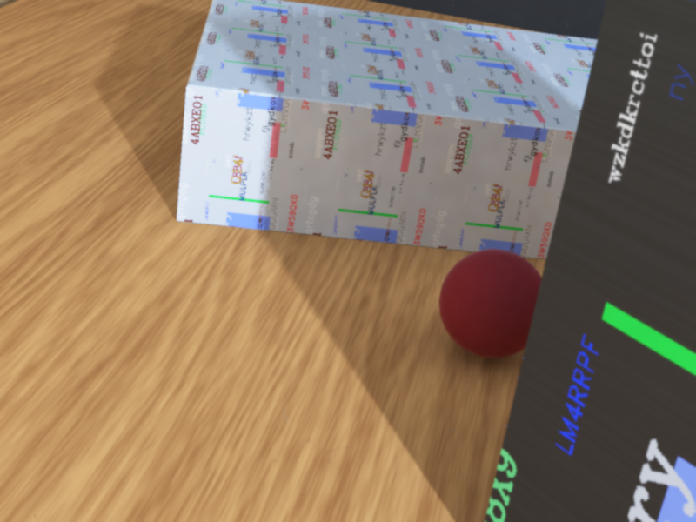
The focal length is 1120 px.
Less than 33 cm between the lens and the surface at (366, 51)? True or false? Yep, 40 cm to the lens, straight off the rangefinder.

false

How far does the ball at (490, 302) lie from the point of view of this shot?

29 cm

